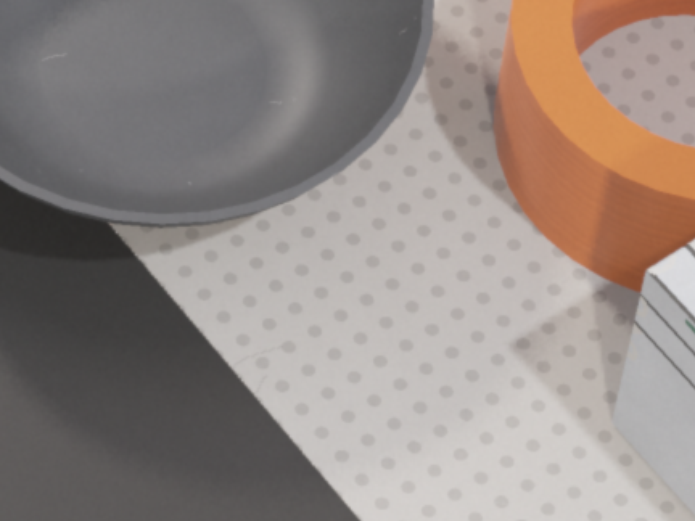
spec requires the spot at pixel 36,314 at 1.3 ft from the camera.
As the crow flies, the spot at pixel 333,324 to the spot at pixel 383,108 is 0.2 ft.
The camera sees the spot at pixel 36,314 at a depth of 4.4 ft.
